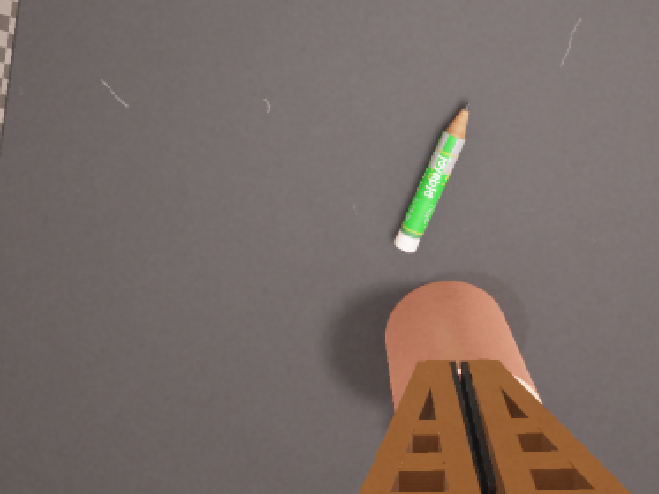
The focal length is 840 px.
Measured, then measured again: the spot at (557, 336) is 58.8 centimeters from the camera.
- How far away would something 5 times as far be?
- 294 centimeters
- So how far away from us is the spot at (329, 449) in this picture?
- 62.2 centimeters
